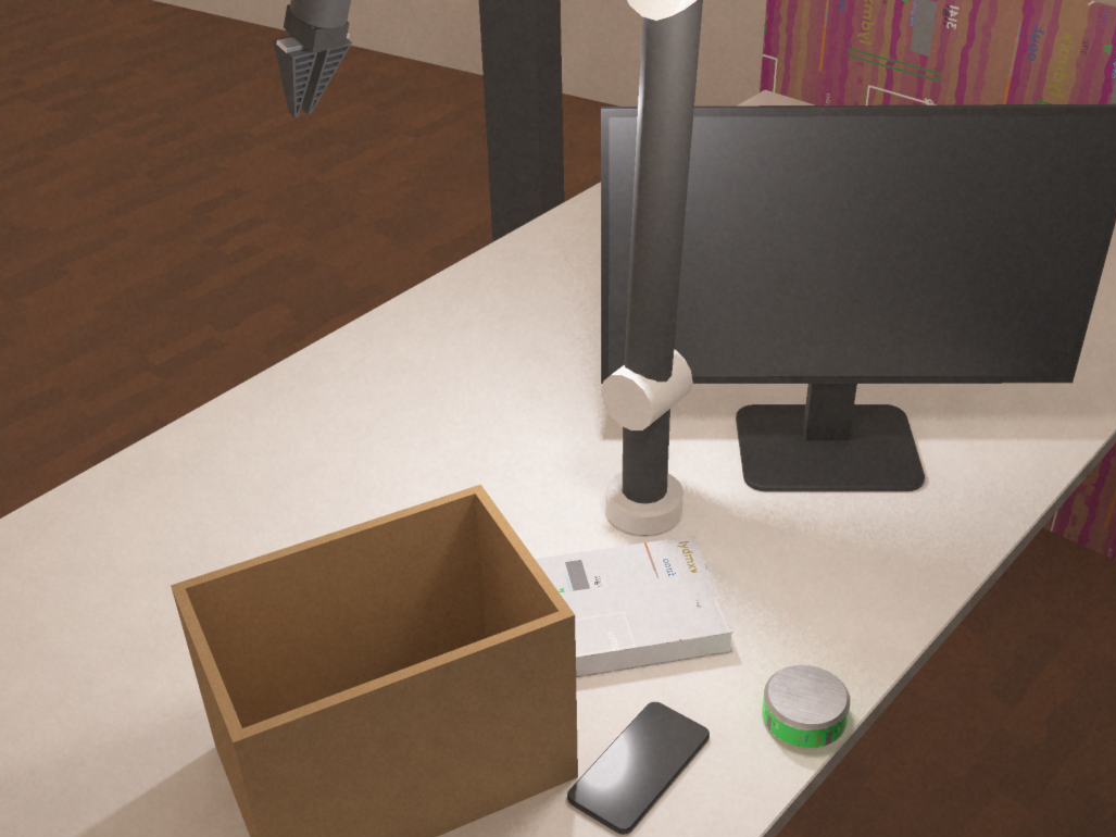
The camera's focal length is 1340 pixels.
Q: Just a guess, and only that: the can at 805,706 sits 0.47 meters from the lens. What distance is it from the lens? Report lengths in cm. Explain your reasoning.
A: True size ≈ 8.2 cm
Opposite edges: (763, 700), (847, 712)
Size in pixels = √((847 - 763)² + (712 - 700)²) = 85 px
Depth = focal length × true size / size in pixels = 1340 × 8.2 / 85 = 129.3 cm
